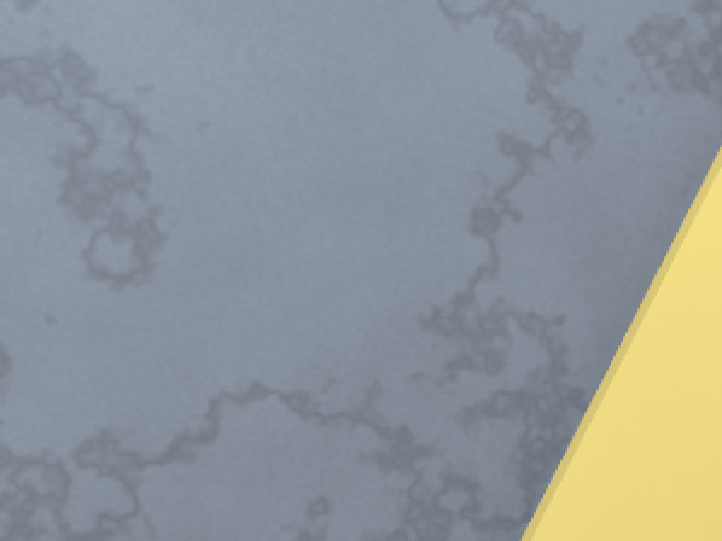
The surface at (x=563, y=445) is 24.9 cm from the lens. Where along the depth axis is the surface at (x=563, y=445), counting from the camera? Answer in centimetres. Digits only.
24.9

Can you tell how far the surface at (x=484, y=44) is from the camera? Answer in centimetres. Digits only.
23.5

